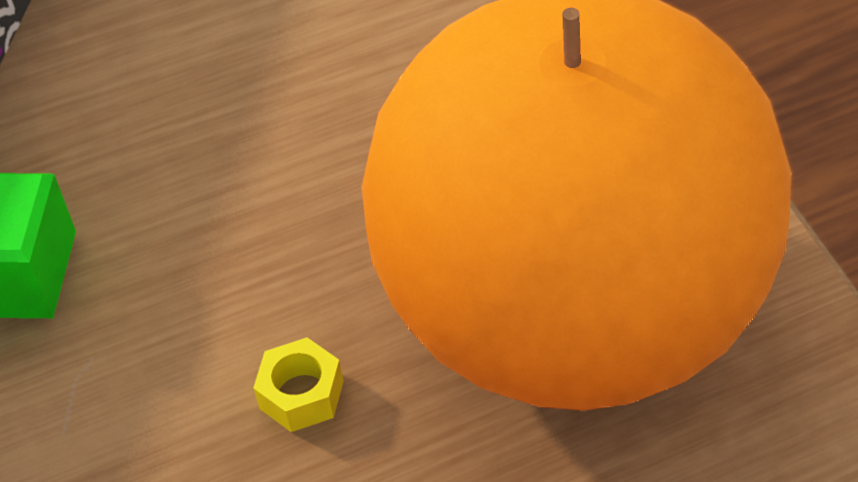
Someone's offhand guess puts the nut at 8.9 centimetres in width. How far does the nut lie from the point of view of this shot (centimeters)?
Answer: 31
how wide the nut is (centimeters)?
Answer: 1.4
